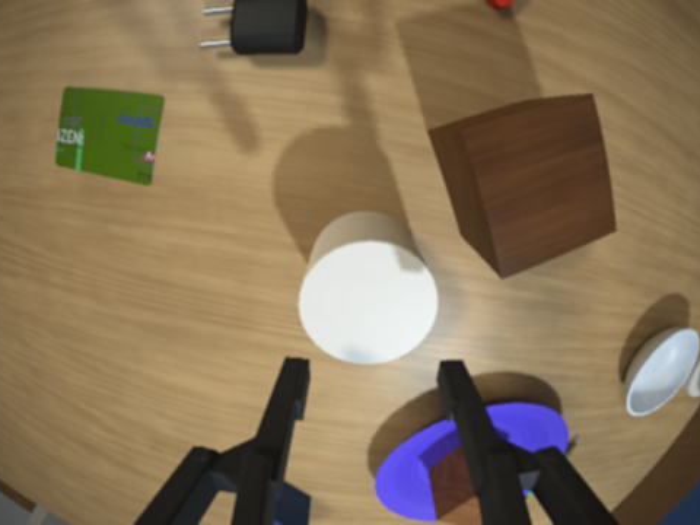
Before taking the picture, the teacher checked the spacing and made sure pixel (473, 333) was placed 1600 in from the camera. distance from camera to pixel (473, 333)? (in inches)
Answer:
Roughly 8.5 in. The 1600 in figure must have the wrong number or unit.
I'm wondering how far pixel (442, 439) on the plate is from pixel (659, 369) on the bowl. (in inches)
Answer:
8.8 in
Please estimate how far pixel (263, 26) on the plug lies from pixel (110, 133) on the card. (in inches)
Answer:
4.5 in
